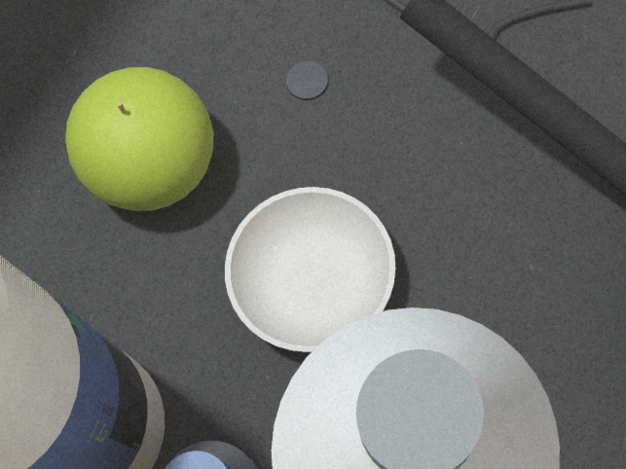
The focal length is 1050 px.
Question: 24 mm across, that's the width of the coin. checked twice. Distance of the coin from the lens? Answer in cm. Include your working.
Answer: Actual size ≈ 2.4 cm, as given
Edges: (286, 80), (327, 80)
Apparent size = 327 - 286 = 41 px
Distance = focal length × actual size / apparent size = 1050 × 2.4 / 41 = 61.5 cm
